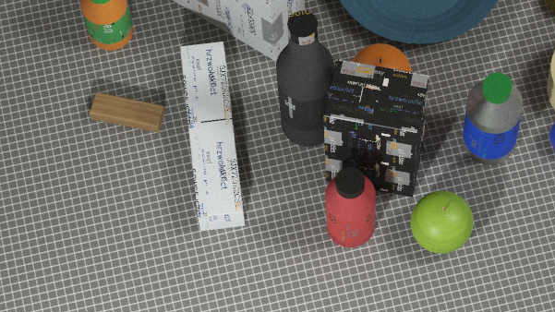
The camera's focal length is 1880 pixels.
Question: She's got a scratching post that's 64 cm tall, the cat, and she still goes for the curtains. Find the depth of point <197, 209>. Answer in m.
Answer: 1.99

